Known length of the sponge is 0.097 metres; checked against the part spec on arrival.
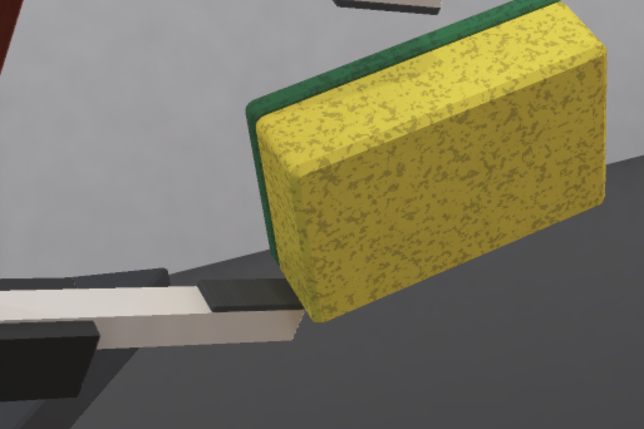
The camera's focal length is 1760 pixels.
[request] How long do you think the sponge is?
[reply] The overall length of the sponge works out to 0.097 metres.
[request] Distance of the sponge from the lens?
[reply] The camera sees the sponge at a depth of 0.446 metres.
